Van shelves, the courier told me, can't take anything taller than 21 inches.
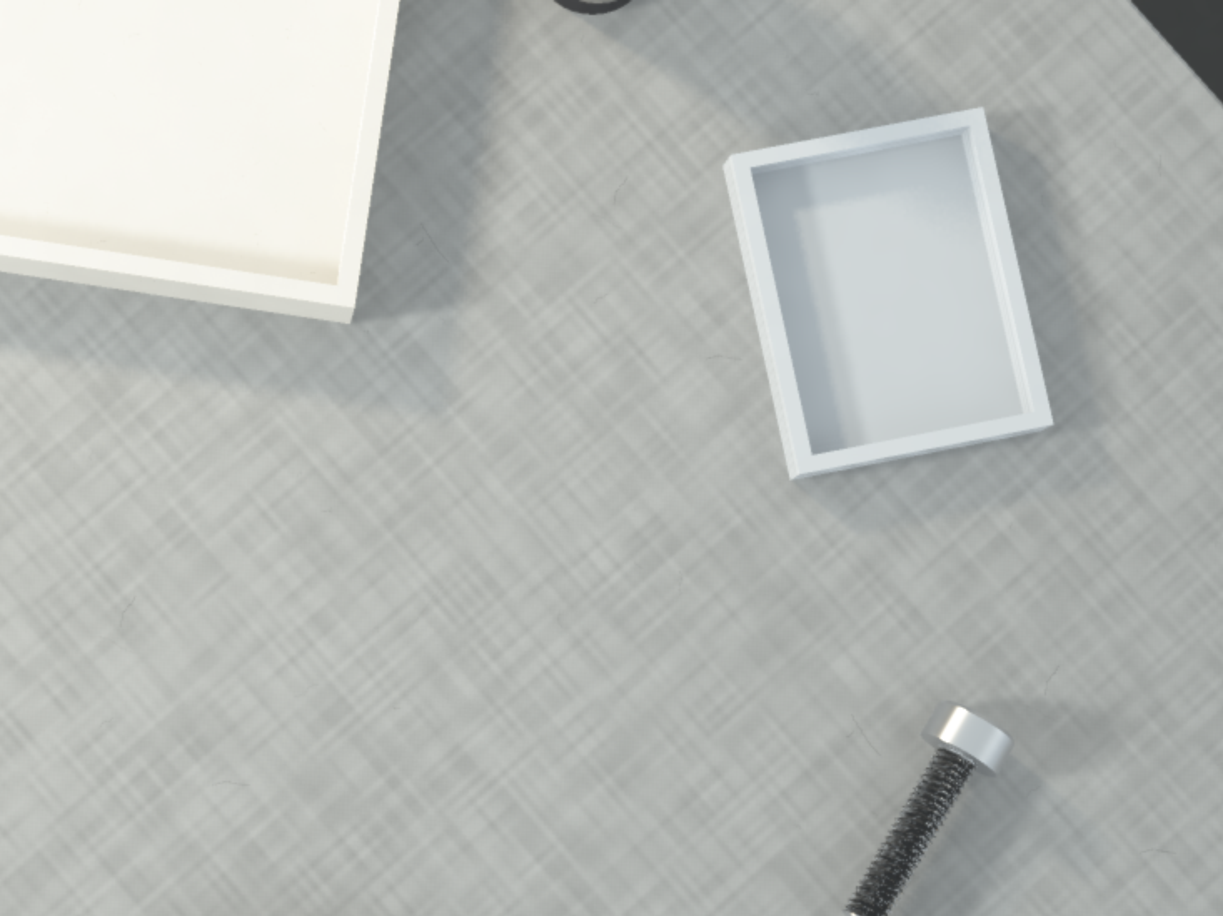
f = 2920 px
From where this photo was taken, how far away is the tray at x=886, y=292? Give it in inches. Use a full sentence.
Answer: The distance from the camera to the tray at x=886, y=292 is 41.8 inches.
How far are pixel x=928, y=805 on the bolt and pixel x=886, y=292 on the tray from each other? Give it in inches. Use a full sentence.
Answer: Measured in 3D, the distance from pixel x=928, y=805 on the bolt to pixel x=886, y=292 on the tray is 7.4 inches.
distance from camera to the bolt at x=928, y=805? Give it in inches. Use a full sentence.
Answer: In camera coordinates, the bolt at x=928, y=805 has a depth of 40.5 inches.
